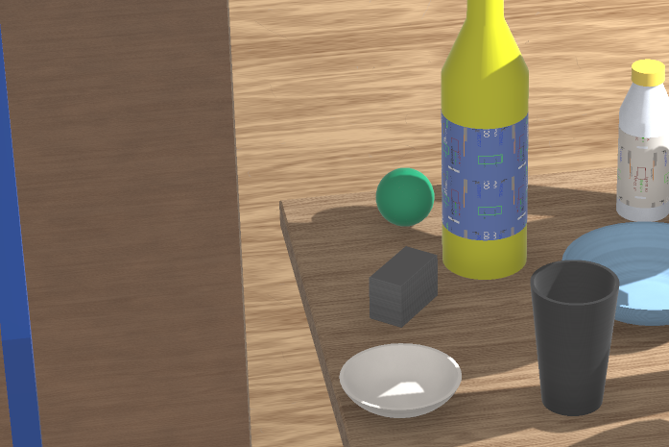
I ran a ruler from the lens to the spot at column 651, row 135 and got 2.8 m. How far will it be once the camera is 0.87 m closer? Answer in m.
1.93 m

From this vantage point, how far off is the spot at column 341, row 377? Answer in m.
about 2.53 m

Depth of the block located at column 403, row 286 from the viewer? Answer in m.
about 2.65 m

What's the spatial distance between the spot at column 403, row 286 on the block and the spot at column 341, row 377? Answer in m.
about 0.16 m

